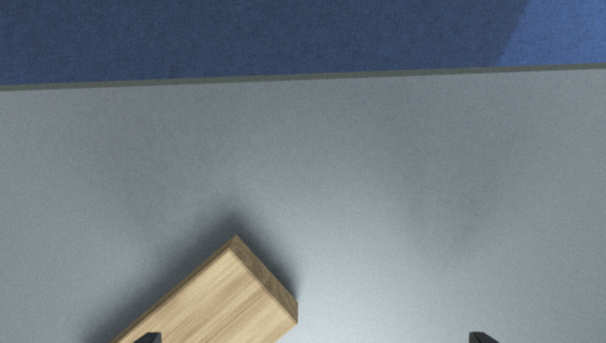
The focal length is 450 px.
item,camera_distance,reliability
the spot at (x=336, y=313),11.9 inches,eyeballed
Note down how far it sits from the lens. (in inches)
about 5.5 inches
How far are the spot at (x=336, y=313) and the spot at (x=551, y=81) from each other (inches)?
about 3.8 inches
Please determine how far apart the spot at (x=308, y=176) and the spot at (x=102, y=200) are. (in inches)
about 2.5 inches
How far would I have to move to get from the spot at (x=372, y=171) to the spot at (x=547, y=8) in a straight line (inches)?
about 42.7 inches
